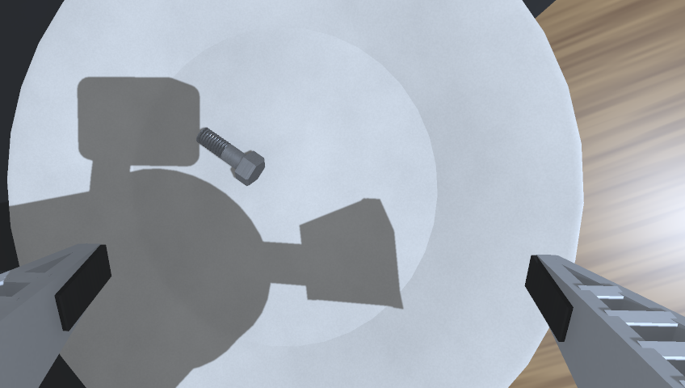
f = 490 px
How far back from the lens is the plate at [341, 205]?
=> approximately 8.3 in
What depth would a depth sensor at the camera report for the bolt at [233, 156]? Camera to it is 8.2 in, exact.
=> 8.2 in
